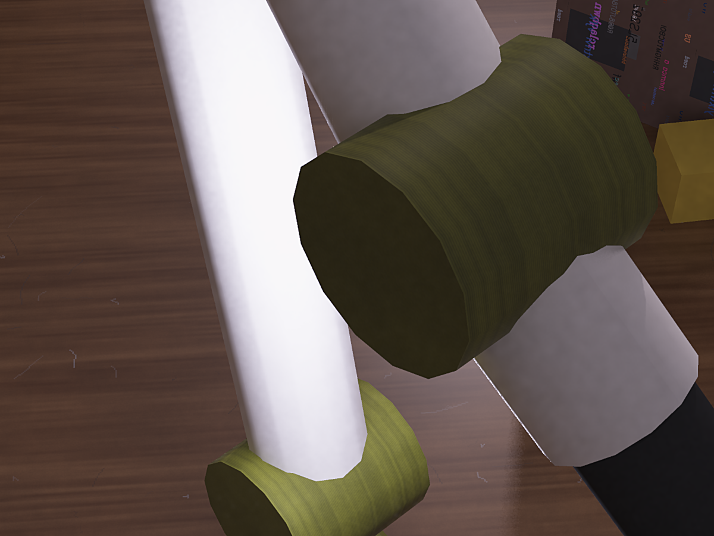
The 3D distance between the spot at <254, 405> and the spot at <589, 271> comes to 11 in.
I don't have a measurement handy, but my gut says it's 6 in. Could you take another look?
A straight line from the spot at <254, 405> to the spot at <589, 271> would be 11 in long.
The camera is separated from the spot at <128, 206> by 39 in.
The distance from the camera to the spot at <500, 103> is 17 in.
